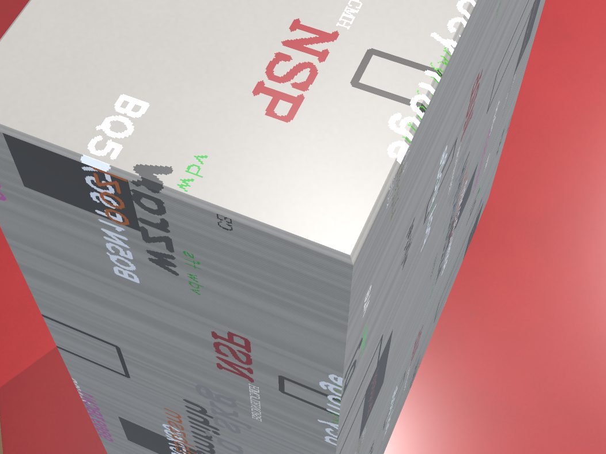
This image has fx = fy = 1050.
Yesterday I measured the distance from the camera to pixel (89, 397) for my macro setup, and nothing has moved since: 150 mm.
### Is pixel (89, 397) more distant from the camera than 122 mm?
yes

